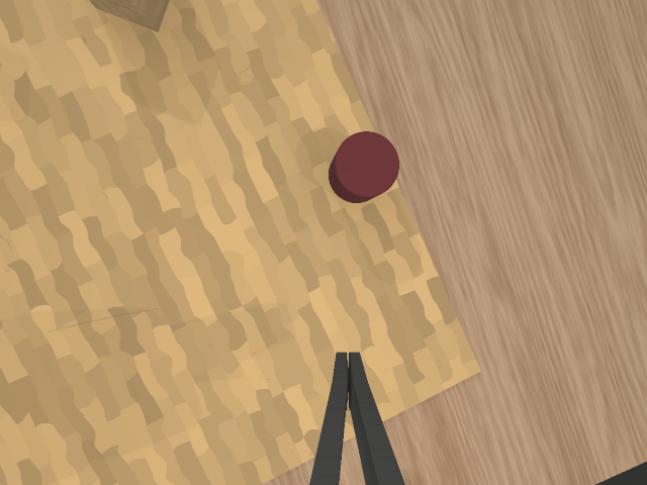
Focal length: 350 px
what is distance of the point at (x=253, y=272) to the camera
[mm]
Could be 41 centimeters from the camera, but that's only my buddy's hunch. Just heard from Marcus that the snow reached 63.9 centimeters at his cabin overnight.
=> 202
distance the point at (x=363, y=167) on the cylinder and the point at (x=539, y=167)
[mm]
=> 124
